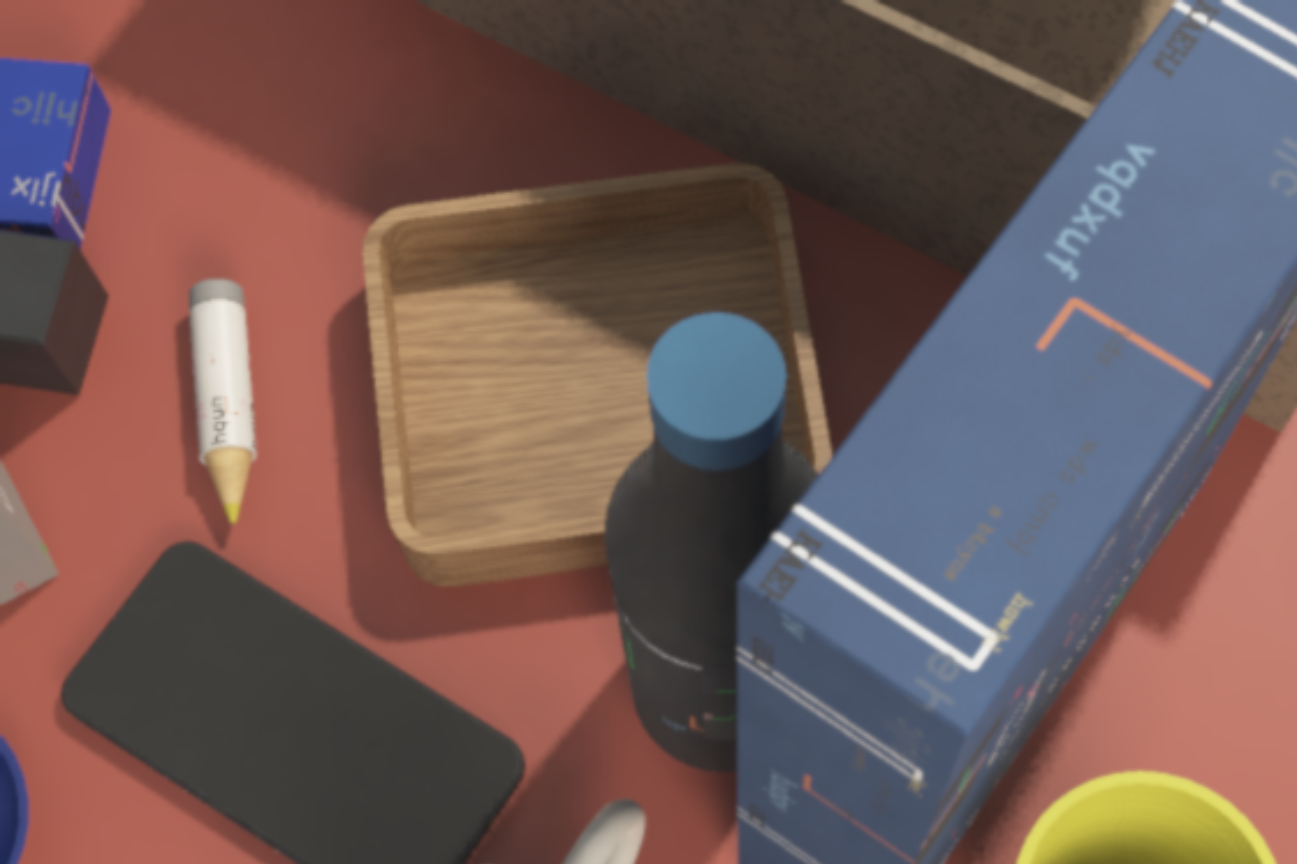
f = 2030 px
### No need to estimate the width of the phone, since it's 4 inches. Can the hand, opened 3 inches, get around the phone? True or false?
False

